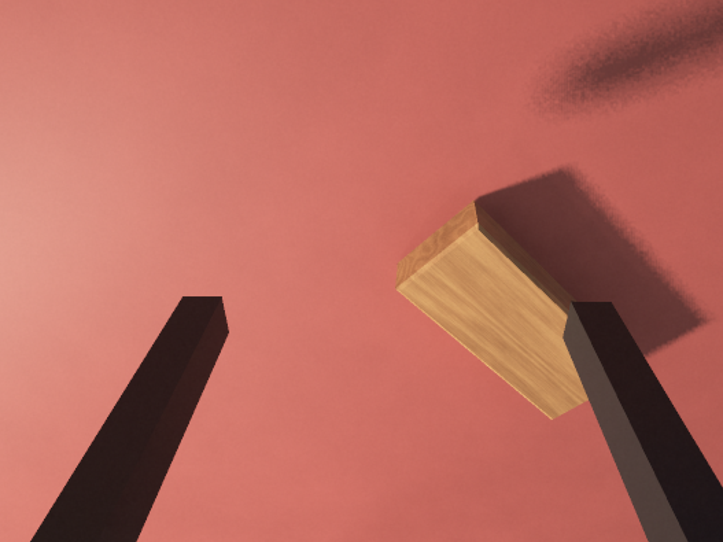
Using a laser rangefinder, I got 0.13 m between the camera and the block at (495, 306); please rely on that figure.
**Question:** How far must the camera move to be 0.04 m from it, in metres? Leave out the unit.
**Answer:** 0.09

